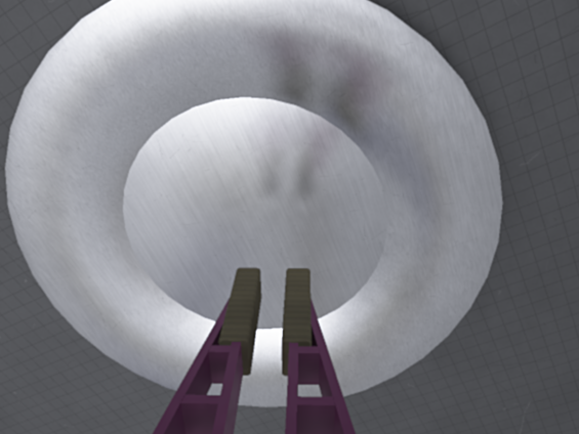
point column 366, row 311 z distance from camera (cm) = 22.7
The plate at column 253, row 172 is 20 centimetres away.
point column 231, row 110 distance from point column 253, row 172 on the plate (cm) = 2.9
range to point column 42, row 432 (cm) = 30
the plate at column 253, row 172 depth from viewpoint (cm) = 20
